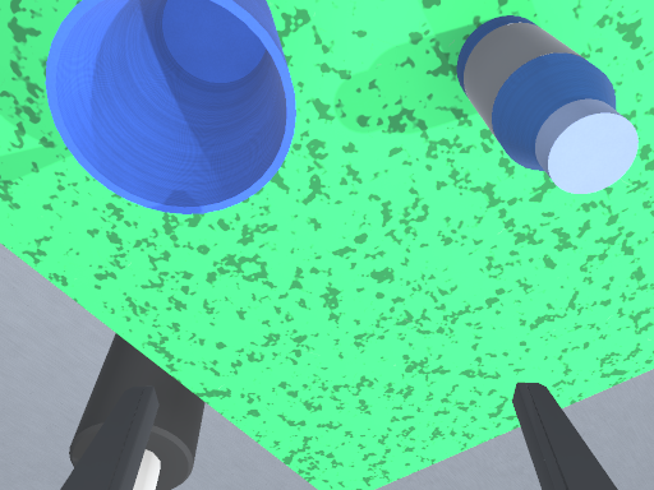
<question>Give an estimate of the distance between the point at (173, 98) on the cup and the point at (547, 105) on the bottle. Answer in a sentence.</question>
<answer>A string stretched from the point at (173, 98) on the cup to the point at (547, 105) on the bottle would measure 0.156 m.</answer>
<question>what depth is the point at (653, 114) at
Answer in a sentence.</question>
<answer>The distance from the camera to the point at (653, 114) is 0.297 m.</answer>
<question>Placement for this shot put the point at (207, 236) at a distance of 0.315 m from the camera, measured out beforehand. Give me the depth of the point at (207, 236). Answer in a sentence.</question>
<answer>In camera coordinates, the point at (207, 236) has a depth of 0.315 m.</answer>
